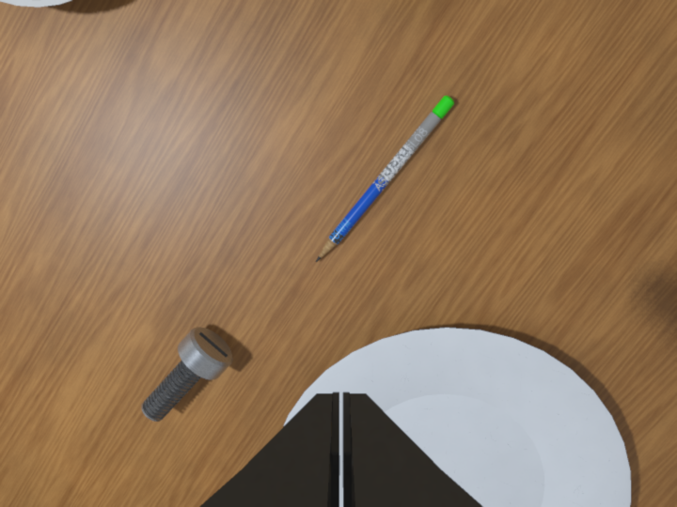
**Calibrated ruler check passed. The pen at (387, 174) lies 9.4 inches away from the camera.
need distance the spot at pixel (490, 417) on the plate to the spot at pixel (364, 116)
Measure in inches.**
6 inches

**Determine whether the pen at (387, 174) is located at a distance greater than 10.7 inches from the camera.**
no

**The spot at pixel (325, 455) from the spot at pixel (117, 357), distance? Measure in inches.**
9.2 inches

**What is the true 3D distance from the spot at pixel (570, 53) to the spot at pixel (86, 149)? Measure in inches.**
8.5 inches

